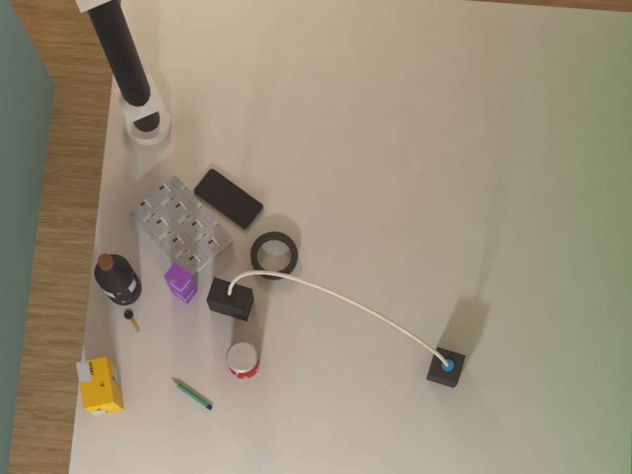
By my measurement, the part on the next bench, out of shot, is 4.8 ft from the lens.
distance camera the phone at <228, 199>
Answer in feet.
9.9 ft.

